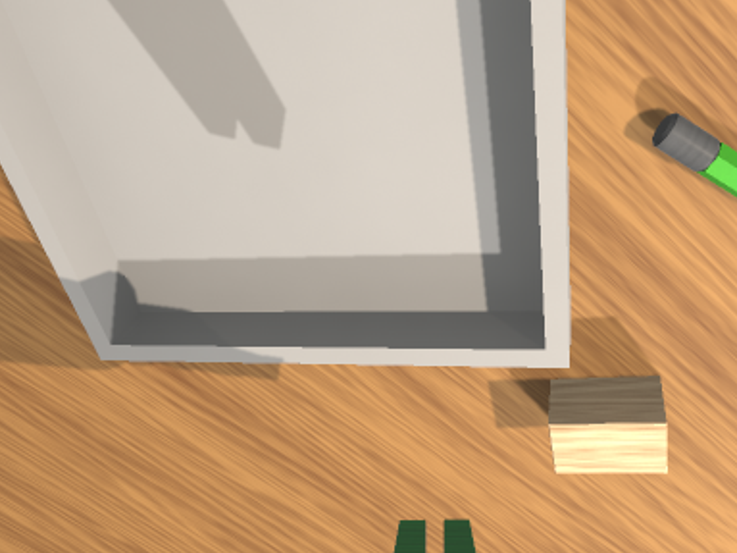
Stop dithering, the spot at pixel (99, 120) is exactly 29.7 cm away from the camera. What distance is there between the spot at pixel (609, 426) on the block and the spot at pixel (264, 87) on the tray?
19.7 cm.

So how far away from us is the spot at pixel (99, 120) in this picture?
29.7 cm.

